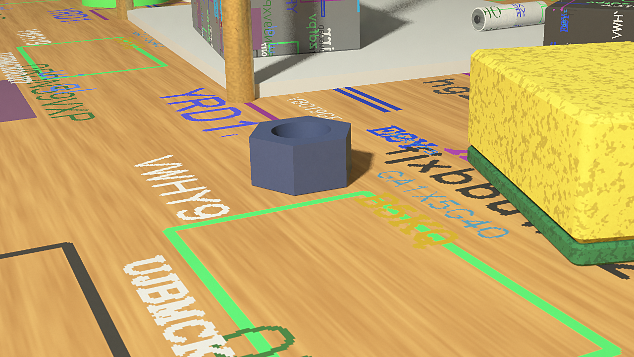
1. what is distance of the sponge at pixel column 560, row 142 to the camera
8.7 inches
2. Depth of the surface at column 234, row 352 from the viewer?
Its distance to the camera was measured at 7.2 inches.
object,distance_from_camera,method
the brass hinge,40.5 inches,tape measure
7.2 inches
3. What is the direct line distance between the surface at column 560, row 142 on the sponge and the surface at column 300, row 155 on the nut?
3.3 inches
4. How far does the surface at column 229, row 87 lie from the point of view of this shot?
15.4 inches
